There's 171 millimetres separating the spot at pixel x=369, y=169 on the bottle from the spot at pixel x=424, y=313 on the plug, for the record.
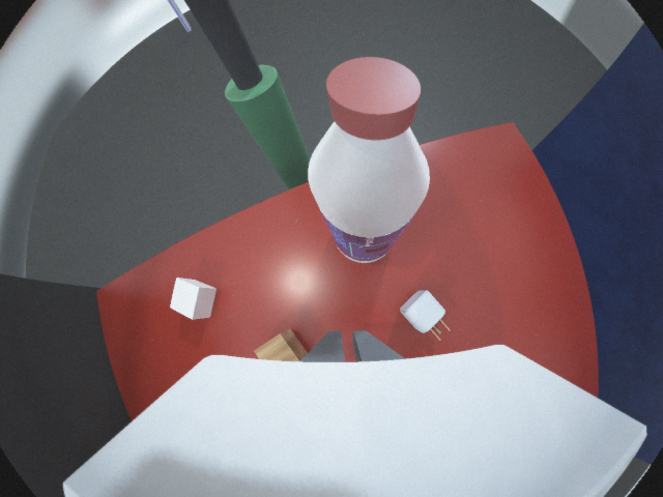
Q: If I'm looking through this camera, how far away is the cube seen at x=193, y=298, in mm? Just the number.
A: 247
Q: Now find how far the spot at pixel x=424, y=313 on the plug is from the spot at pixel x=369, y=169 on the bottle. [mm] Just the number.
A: 171
